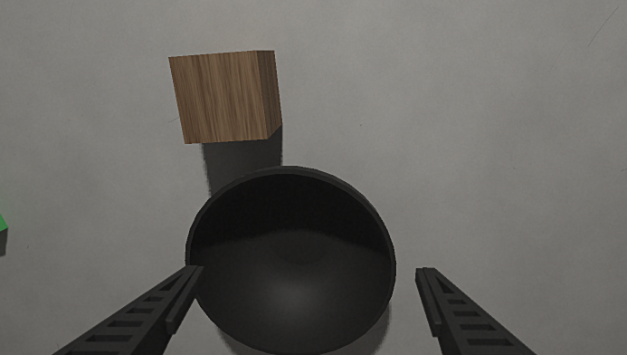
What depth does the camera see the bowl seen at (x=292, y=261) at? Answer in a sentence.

The camera sees the bowl seen at (x=292, y=261) at a depth of 29.3 cm.

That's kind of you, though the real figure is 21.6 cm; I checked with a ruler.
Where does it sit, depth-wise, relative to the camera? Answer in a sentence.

The z-distance from the camera to the bowl seen at (x=292, y=261) is 21.6 cm.

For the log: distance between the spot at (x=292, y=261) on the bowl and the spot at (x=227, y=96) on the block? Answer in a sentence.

Going straight from the spot at (x=292, y=261) on the bowl to the spot at (x=227, y=96) on the block covers 10.2 cm.

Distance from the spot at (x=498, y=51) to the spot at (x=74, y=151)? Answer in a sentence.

The straight-line distance between the spot at (x=74, y=151) and the spot at (x=498, y=51) is 22.2 cm.

